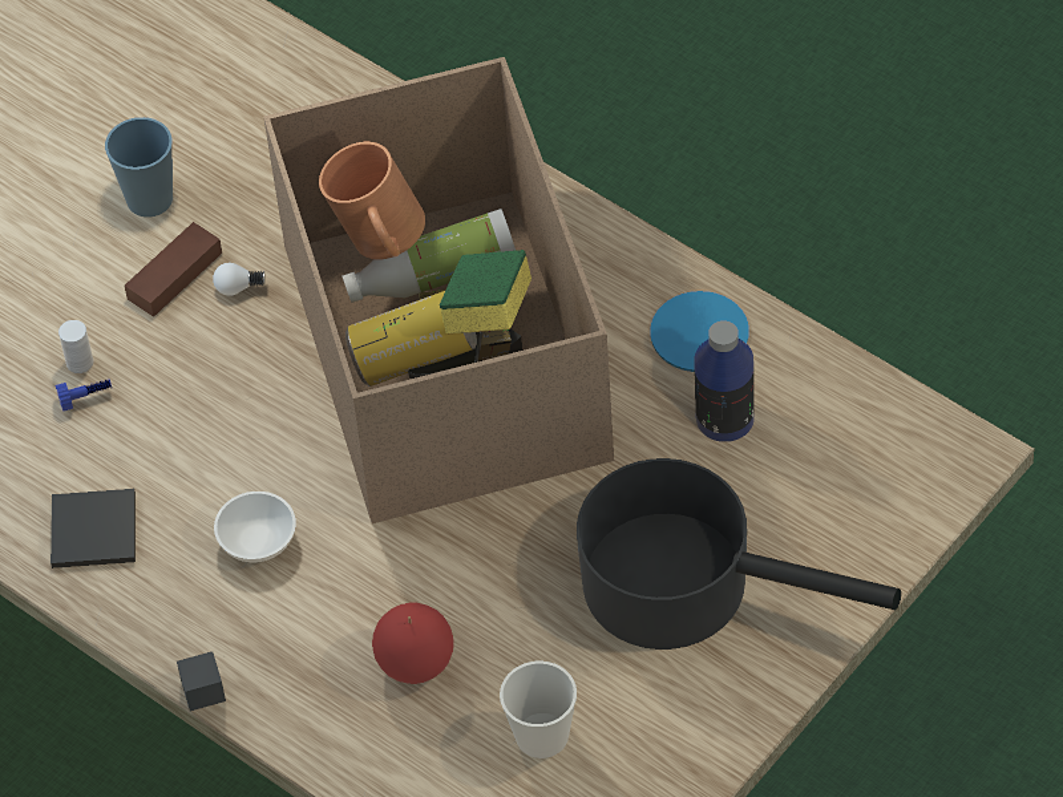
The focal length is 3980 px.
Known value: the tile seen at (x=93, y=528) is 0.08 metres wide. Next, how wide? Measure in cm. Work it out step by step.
Physical span ~ 8.0 cm, as given
Answer: 8.0 cm
